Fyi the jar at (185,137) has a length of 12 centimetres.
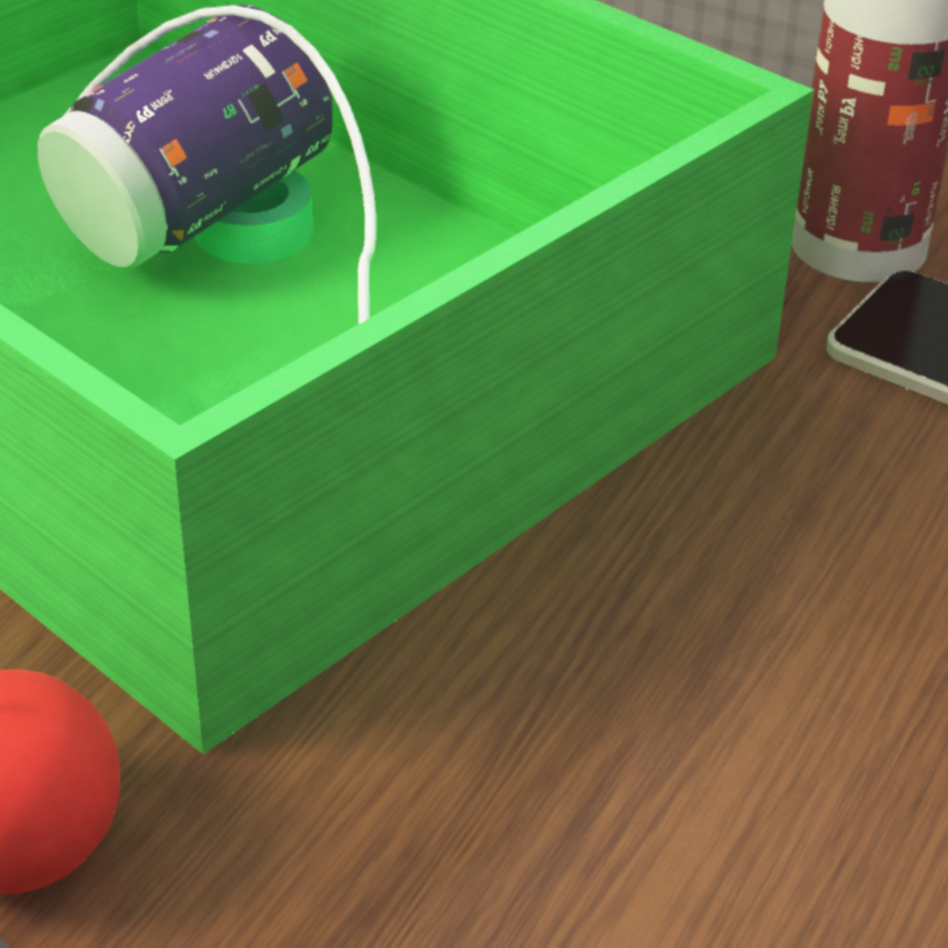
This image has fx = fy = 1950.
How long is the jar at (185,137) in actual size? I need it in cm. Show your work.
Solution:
Real size = 12.0 cm (given)
There's nothing to calculate: the length is 12.0 cm.
